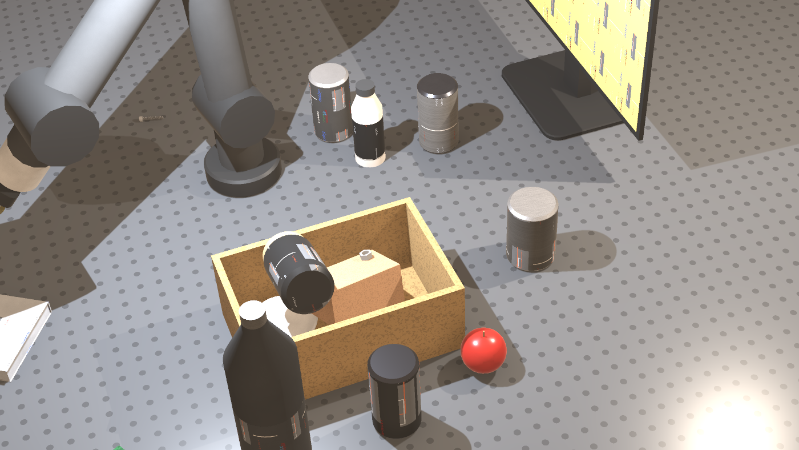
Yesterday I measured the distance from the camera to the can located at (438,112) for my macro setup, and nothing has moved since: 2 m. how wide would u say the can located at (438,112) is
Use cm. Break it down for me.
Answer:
Depth ≈ 200.0 cm (as stated)
Edges: (417, 113), (457, 113)
Span in pixels = 457 − 417 = 40 px
Focal length ≈ 1260 px
True span = depth × span in pixels / focal length = 200.0 × 40 / 1260 = 6.3 cm
